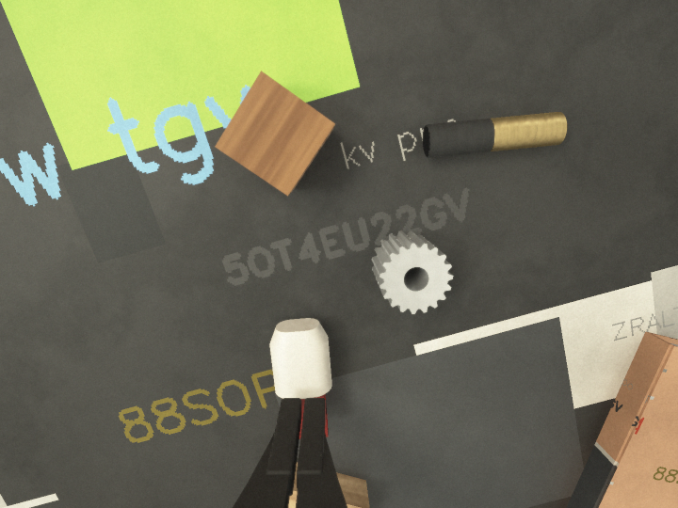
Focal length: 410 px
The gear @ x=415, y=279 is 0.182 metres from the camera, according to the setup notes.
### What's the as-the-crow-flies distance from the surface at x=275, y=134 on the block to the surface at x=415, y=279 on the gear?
Approx. 0.085 metres

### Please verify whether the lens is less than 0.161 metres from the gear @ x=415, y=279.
No

